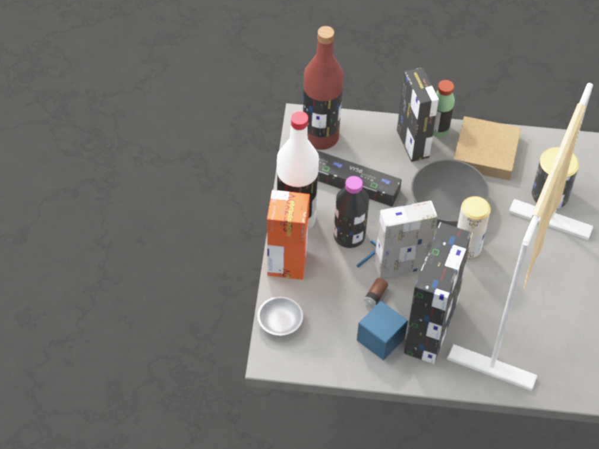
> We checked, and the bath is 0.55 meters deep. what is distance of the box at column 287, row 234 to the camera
Looks like 2.44 meters.
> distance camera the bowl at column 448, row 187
Maybe 2.68 meters.
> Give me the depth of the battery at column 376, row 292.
2.51 meters or so.
